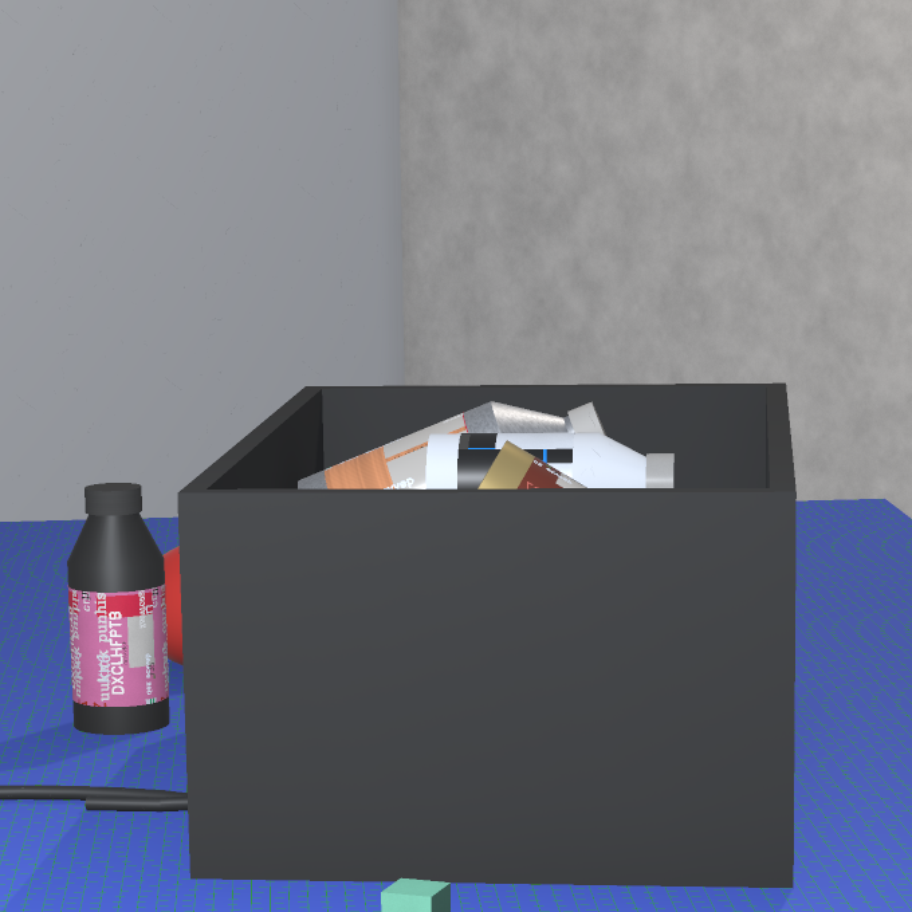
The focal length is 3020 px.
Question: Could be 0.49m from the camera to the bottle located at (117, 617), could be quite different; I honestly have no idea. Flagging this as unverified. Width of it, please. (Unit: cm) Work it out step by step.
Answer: Depth ≈ 158.8 cm
Edges: (69, 610), (165, 607)
Size in pixels = √((165 − 69)² + (610 − 607)²) = 96 px
Physical size = depth × size in pixels ÷ focal length = 158.8 × 96 ÷ 3020 = 5.0 cm
